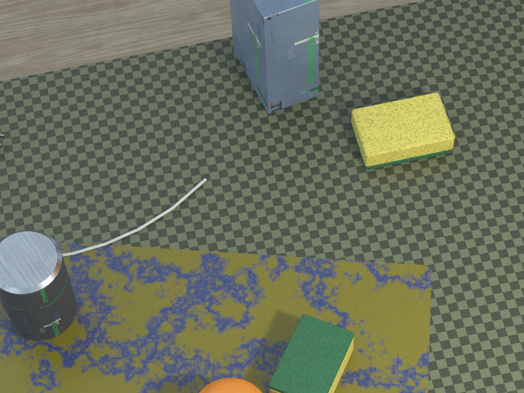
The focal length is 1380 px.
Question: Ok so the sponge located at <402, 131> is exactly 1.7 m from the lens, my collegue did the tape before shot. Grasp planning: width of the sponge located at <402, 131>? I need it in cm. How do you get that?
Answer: Distance ~ 170.0 cm (from the question)
Endpoints: (396, 100), (409, 161)
Size in the image = sqrt((409 - 396)**2 + (161 - 100)**2) = 62 px
Actual size = distance * size in the image / focal length = 170.0 * 62 / 1380 = 7.6 cm
